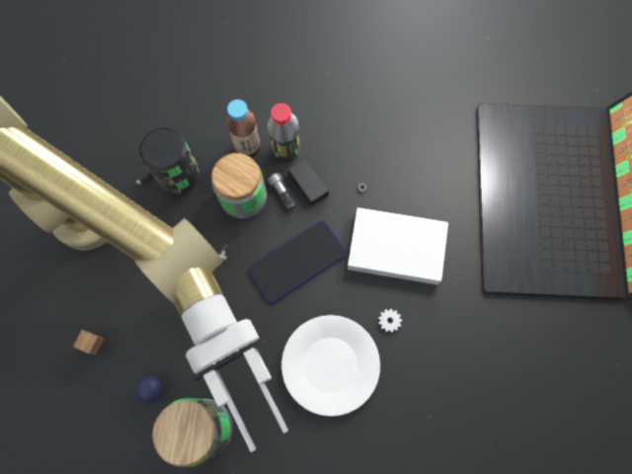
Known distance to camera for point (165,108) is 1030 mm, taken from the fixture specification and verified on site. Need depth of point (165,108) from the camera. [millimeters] 1030 millimetres.
